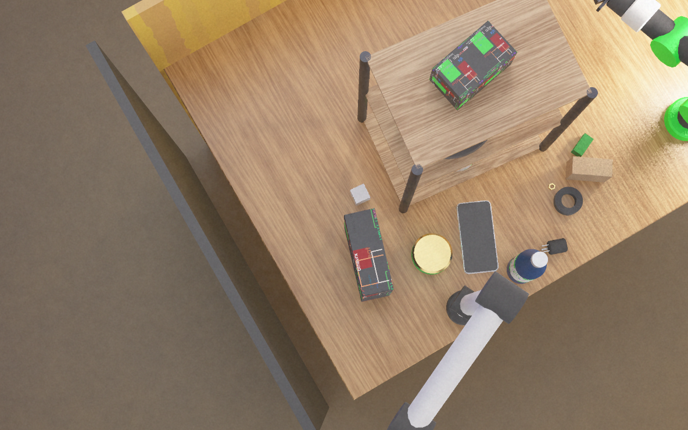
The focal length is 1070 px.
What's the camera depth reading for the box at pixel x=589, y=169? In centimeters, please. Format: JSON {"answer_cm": 223}
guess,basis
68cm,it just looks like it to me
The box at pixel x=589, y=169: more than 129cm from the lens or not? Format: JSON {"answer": true}
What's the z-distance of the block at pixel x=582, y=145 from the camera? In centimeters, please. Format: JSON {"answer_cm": 228}
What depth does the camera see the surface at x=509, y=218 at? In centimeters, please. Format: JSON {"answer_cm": 228}
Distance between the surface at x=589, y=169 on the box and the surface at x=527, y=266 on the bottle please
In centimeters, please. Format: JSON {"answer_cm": 28}
